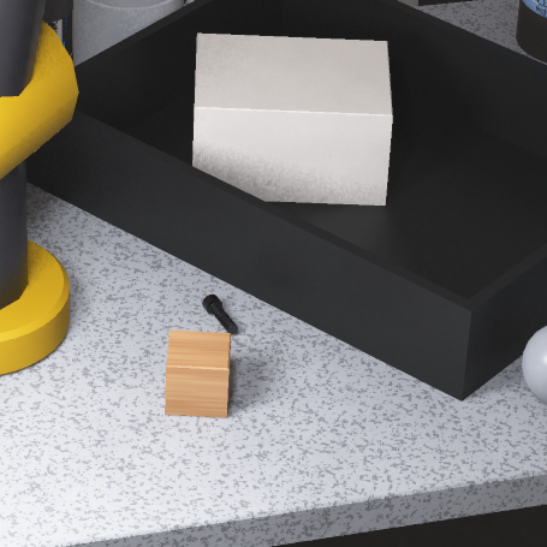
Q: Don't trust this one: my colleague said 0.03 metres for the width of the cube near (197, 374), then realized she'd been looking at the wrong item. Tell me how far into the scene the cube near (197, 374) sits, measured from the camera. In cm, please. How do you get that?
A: Actual size ≈ 4.1 cm
Opposite edges: (166, 372), (228, 375)
Size in pixels = √((228 − 166)² + (375 − 372)²) = 62 px
Focal length ≈ 2780 px
Distance from the camera = focal length × actual size ÷ size in pixels = 2780 × 4.1 ÷ 62 = 183.8 cm
